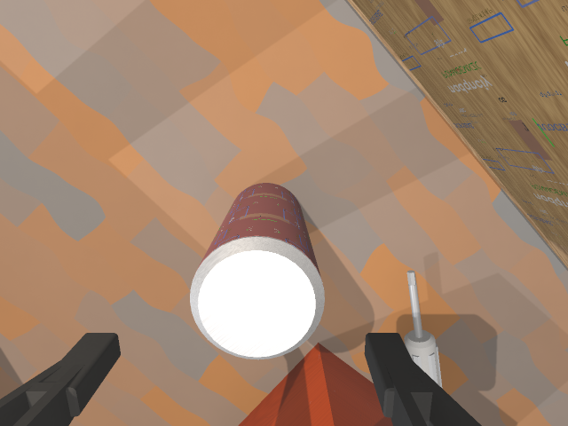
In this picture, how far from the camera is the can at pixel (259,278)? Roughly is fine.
I'd estimate 0.14 m.
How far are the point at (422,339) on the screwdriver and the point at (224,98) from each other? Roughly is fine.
That's roughly 0.23 m.
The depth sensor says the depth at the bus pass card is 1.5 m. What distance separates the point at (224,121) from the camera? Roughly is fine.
Approximately 0.25 m.
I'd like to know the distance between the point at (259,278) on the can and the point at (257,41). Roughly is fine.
Roughly 0.17 m.
